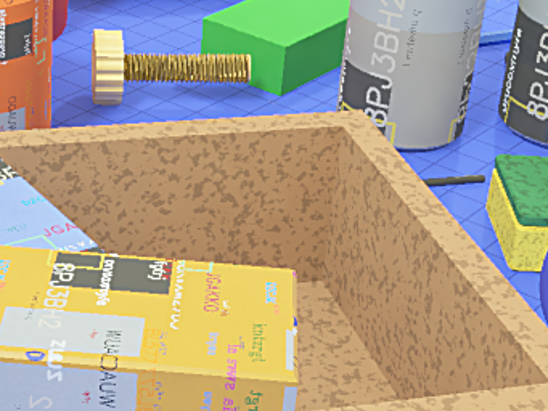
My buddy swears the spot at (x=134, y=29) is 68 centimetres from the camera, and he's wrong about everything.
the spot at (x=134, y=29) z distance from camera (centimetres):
82.9
